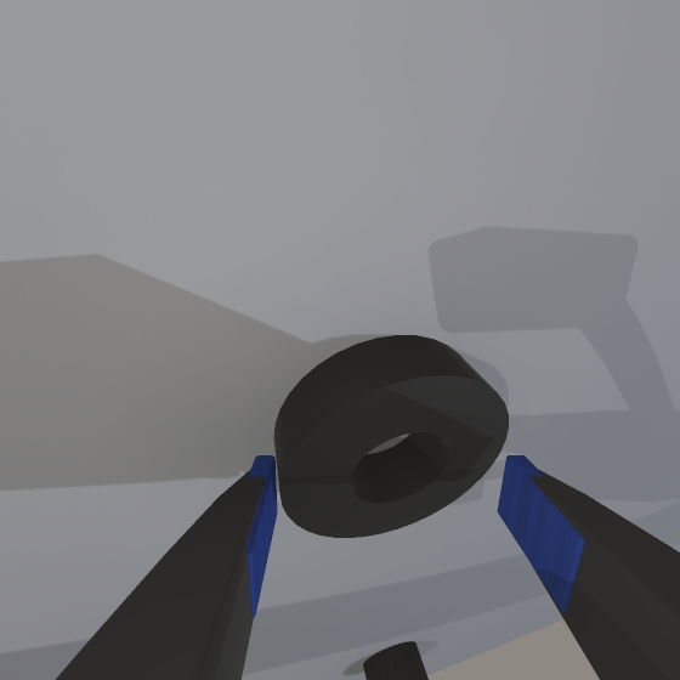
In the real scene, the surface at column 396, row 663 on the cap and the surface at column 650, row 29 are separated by 386 millimeters, point to point.
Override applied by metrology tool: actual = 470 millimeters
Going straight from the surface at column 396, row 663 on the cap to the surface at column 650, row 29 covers 470 millimeters.
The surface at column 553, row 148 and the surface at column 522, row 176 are 10 millimeters apart.
